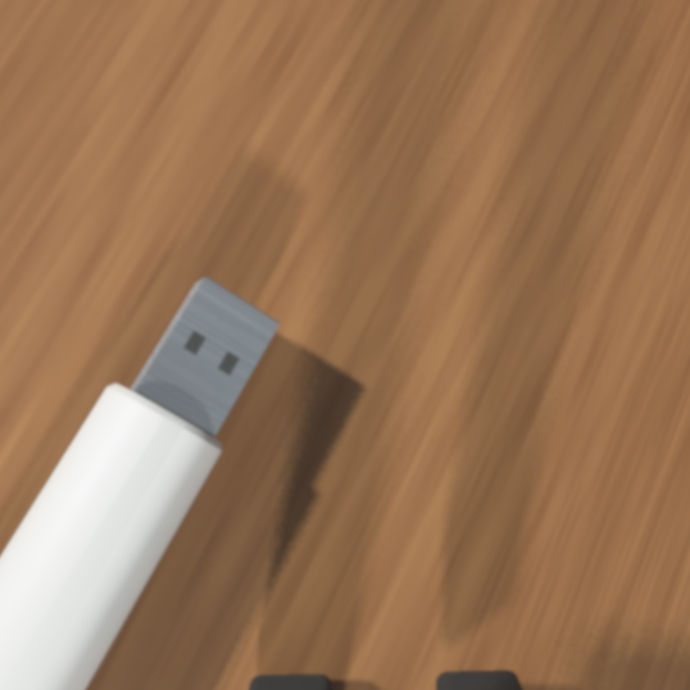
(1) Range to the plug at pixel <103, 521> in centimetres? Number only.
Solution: 5.8
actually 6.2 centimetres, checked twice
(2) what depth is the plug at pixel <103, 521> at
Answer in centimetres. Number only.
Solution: 6.2
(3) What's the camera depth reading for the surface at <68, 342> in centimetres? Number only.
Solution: 7.2
